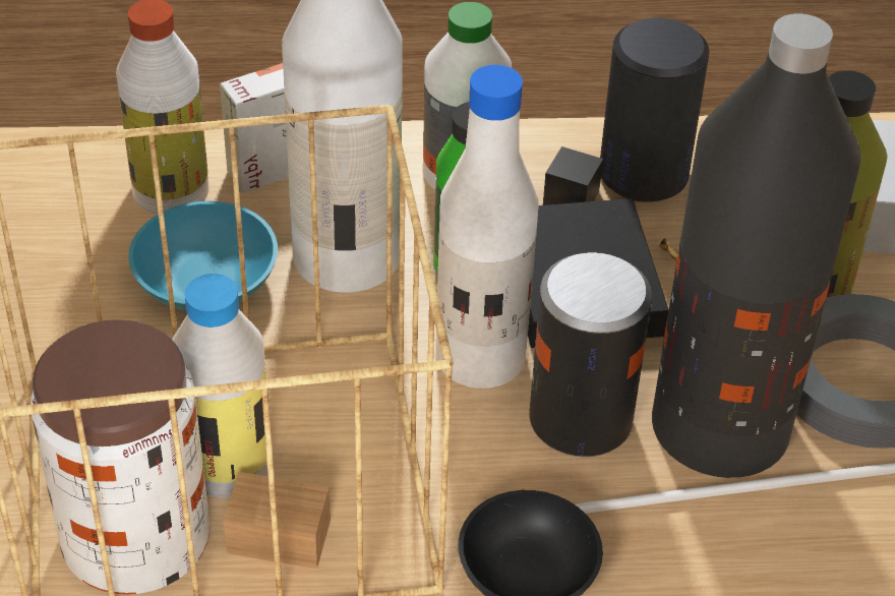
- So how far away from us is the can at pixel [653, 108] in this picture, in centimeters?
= 118.9
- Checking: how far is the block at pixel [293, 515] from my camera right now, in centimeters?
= 101.1
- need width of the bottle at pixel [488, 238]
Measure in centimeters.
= 5.8
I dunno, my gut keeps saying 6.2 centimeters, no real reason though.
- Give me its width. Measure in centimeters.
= 5.8
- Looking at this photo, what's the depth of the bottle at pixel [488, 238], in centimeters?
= 103.2
